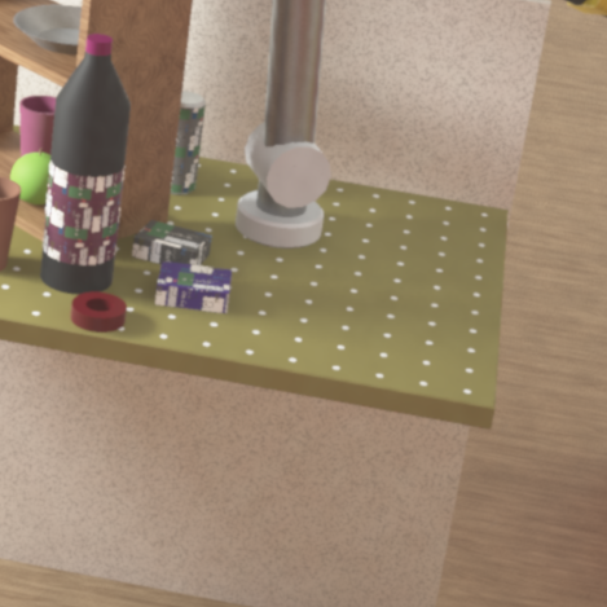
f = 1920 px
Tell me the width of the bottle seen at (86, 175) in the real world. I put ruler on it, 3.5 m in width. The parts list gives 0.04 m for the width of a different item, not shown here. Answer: About 0.08 m, going by the photo. Is 3.5 m a typo?
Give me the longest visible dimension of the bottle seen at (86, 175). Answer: around 0.32 m
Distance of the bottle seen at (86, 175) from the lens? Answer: Somewhere near 2.23 m.
